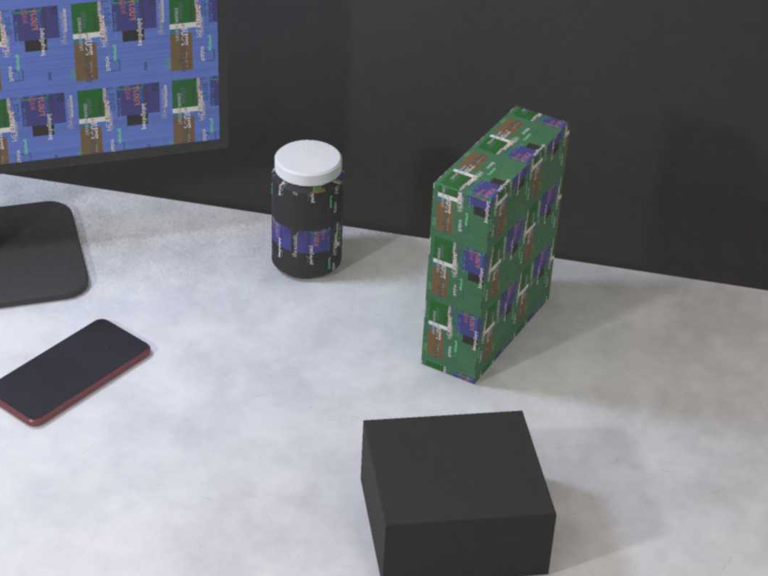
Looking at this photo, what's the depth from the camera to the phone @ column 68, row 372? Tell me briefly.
Somewhere near 1.6 m.
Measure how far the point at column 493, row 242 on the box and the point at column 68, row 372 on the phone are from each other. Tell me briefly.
0.41 m or so.
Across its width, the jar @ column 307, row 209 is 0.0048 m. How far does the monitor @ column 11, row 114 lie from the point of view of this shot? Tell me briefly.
Looks like 1.66 m.
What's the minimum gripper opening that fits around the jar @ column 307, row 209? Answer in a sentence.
About 0.07 m, going by the photo. Is 0.0048 m a typo?
